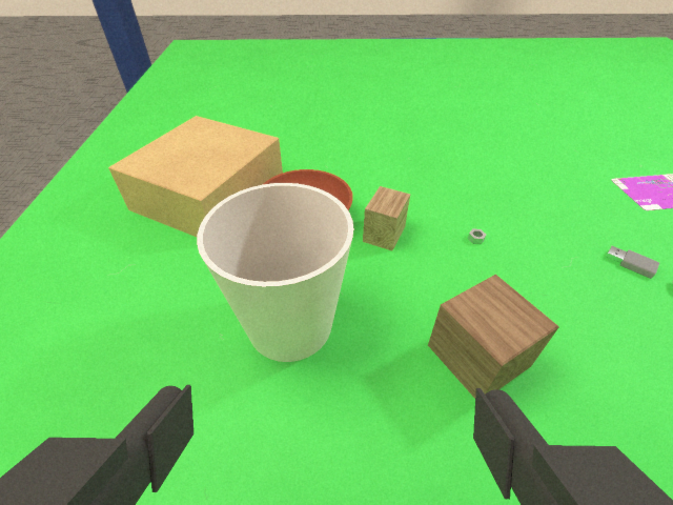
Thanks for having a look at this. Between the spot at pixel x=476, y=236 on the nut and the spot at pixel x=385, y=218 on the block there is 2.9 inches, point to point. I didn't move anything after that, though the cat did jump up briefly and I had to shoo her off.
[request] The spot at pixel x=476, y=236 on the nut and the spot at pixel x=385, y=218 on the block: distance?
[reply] 2.9 inches
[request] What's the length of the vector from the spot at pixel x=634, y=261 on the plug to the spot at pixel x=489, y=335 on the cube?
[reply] about 5.8 inches
